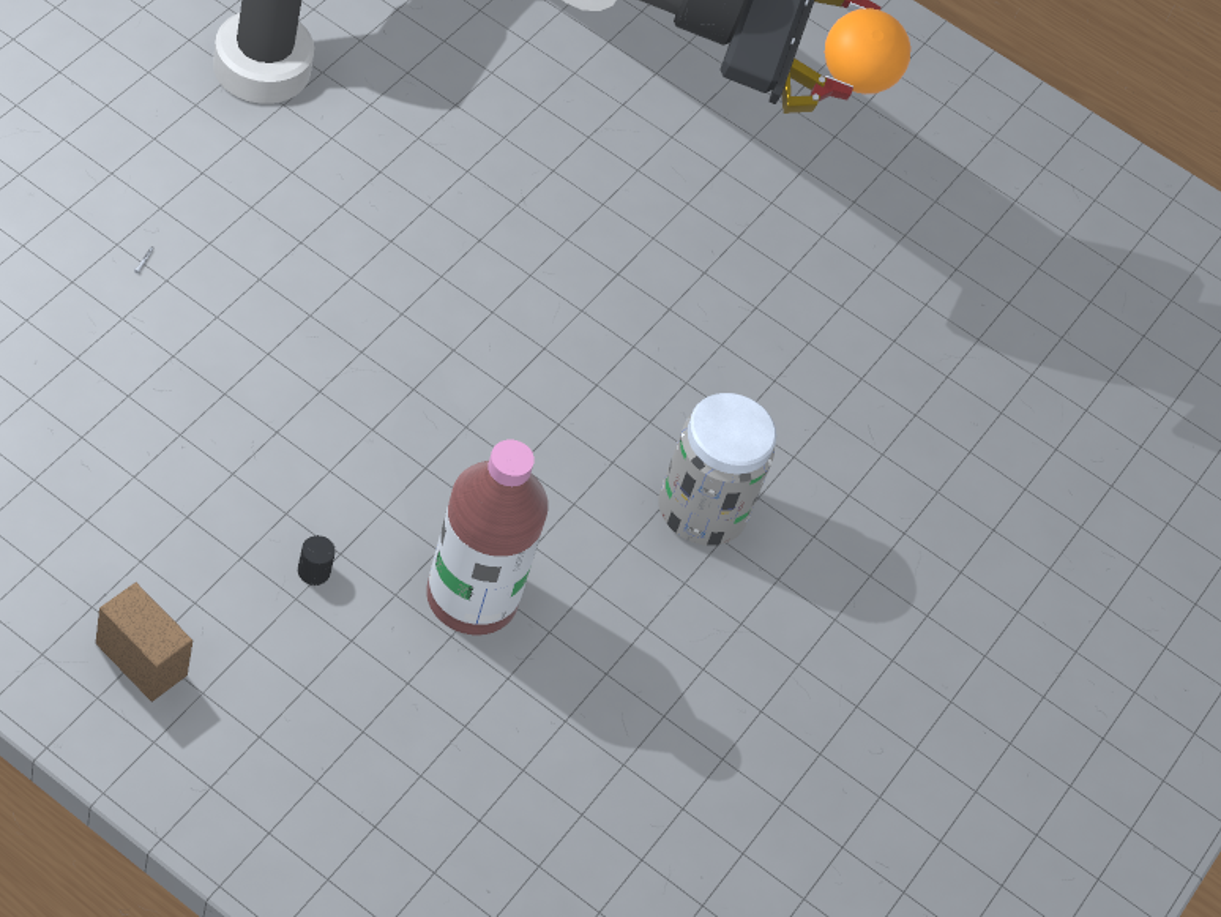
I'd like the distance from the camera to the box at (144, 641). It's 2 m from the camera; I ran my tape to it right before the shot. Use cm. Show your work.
Distance from the camera ≈ 200.0 cm (as stated)
There's nothing to calculate: the depth is 200.0 cm.
